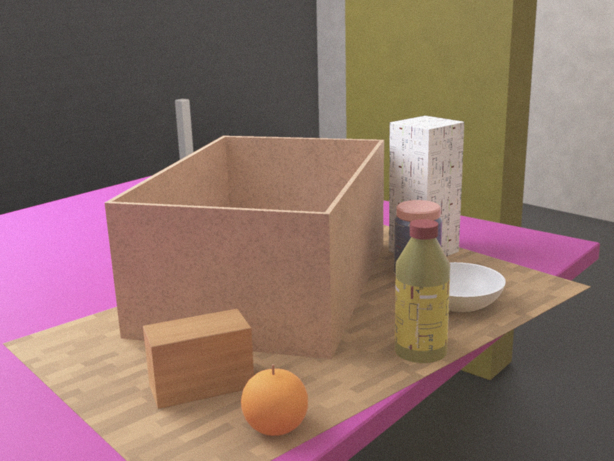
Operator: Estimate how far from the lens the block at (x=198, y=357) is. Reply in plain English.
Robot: 72.6 centimeters.
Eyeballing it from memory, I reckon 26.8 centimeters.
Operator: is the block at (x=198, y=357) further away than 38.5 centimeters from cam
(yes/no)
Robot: yes
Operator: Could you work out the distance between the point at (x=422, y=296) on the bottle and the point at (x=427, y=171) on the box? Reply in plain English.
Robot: About 30.4 centimeters.
